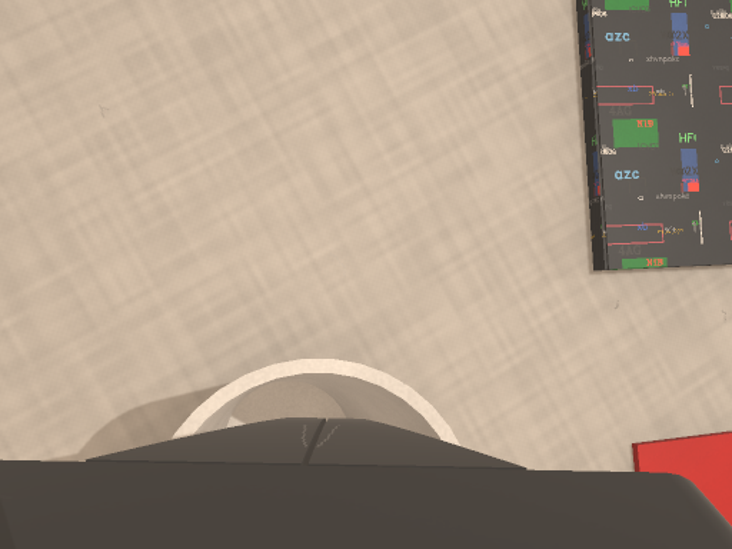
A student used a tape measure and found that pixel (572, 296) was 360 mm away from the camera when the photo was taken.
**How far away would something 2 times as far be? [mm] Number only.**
720

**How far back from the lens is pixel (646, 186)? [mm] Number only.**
355

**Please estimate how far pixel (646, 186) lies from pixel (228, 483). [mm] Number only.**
294

